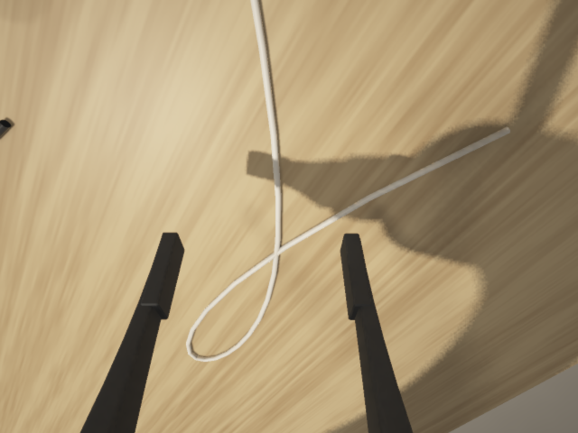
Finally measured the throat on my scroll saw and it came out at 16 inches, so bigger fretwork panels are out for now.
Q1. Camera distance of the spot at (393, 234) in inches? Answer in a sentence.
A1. Along the camera's viewing axis, the spot at (393, 234) is 8.1 inches out.

